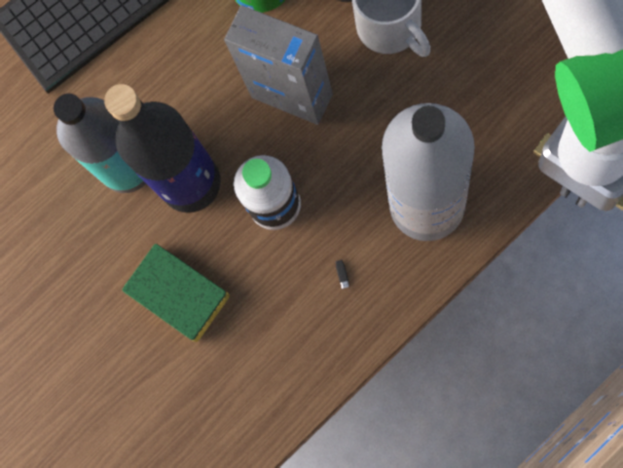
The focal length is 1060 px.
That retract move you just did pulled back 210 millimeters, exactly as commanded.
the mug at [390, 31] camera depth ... 1221 millimeters
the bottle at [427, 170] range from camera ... 984 millimeters
